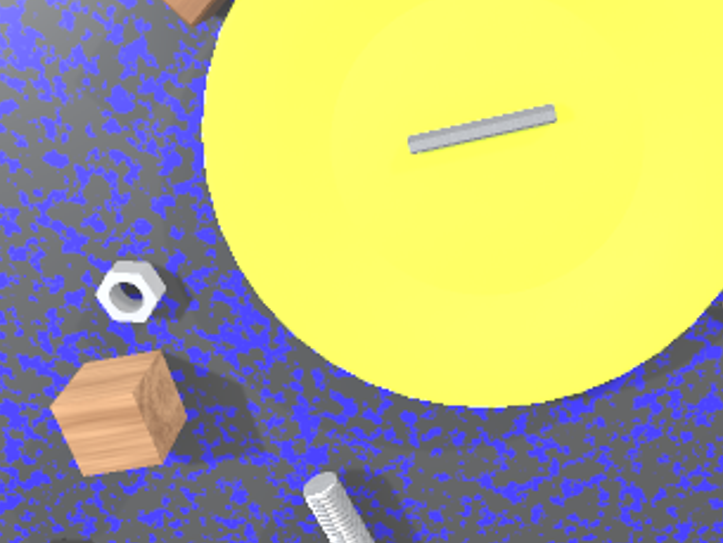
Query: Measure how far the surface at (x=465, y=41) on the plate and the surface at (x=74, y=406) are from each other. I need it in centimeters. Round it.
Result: ~24 centimetres.
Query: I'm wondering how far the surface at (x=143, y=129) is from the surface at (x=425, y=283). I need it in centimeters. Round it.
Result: ~14 centimetres.
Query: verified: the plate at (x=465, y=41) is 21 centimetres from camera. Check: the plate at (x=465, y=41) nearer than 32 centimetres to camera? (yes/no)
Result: Yes.
